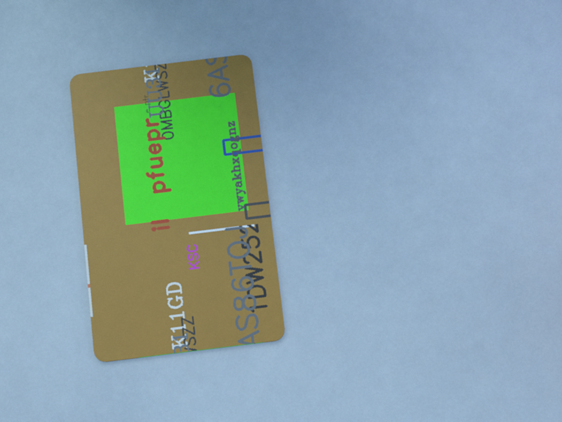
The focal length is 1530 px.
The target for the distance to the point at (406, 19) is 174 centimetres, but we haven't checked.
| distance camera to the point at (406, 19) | 45 centimetres |
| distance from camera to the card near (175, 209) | 44 centimetres |
